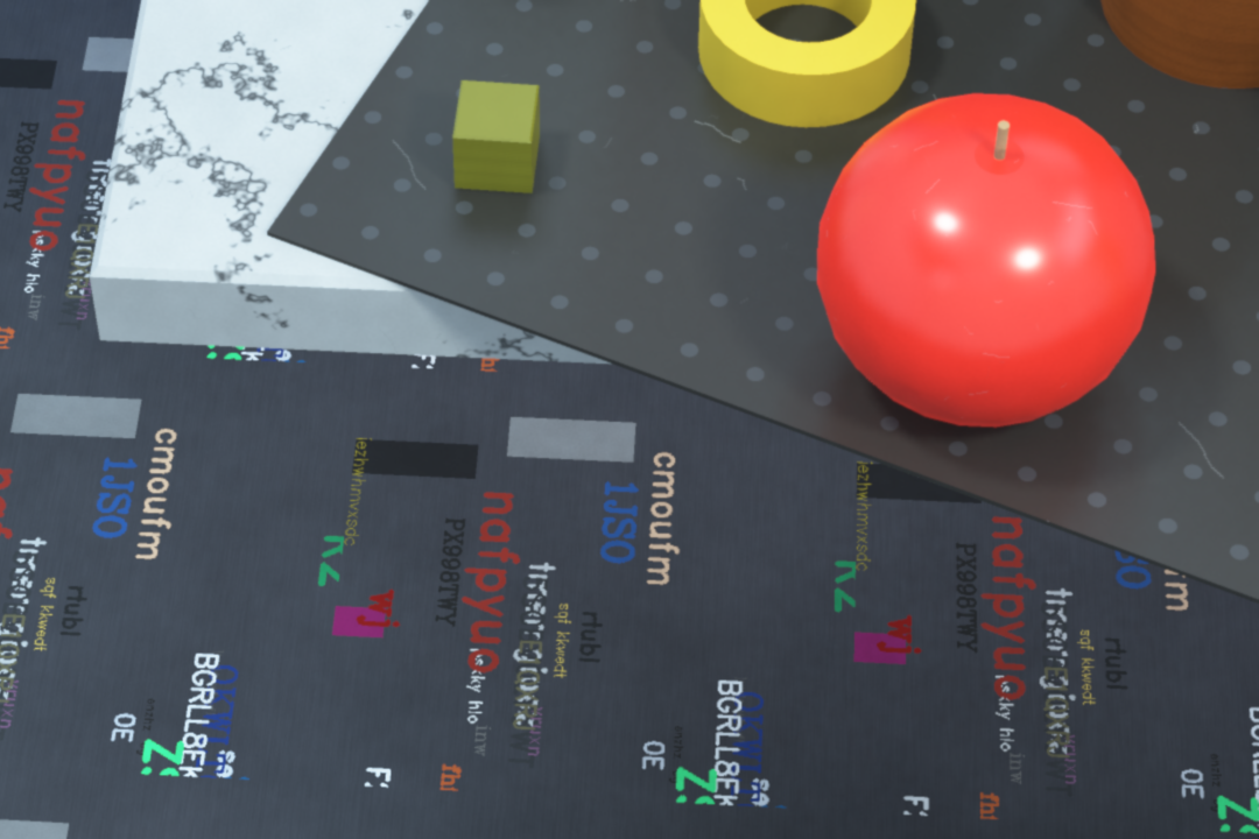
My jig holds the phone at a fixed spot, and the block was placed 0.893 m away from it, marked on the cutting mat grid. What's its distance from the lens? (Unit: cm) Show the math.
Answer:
Distance from the camera ~ 89.3 cm (from the question)
There's nothing to calculate: the depth is 89.3 cm.
